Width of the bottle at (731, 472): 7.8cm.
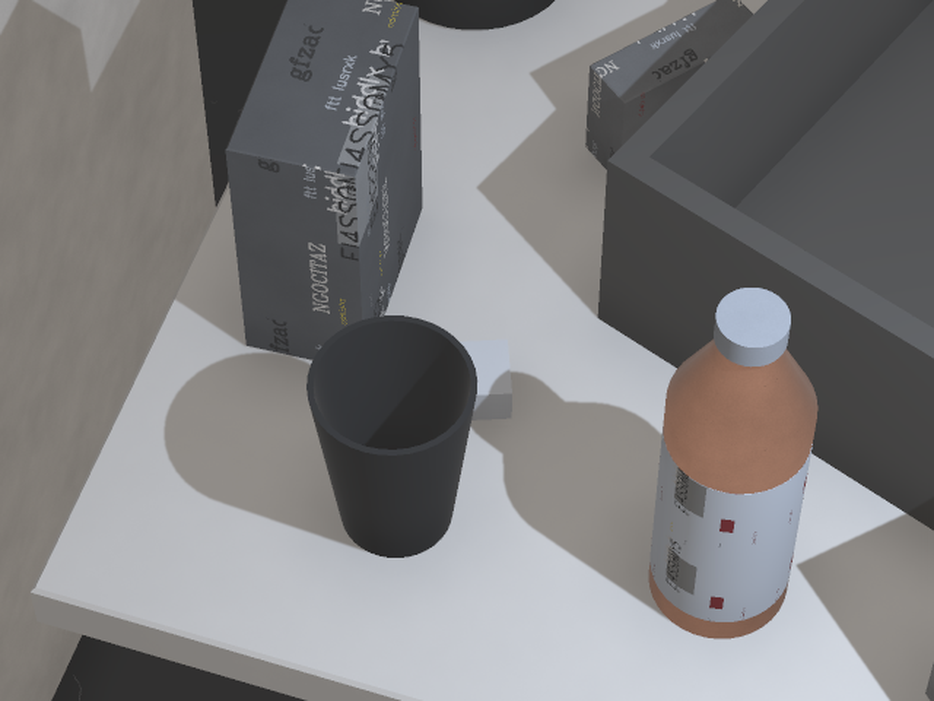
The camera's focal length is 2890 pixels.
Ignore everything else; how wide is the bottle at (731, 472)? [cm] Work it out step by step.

Actual span ≈ 7.8 cm (your figure)
So the width is 7.8 cm.
